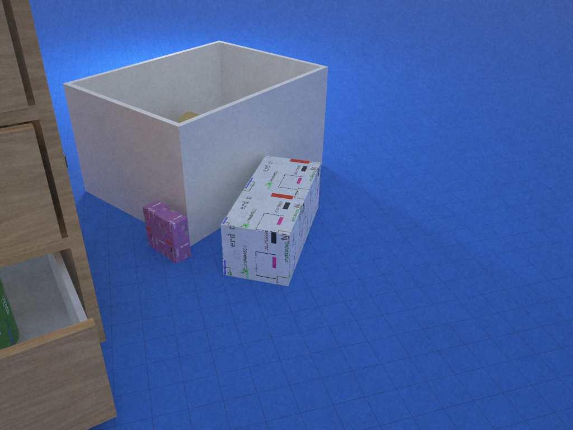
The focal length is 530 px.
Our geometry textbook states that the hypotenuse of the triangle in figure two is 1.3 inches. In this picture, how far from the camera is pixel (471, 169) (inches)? 46 inches
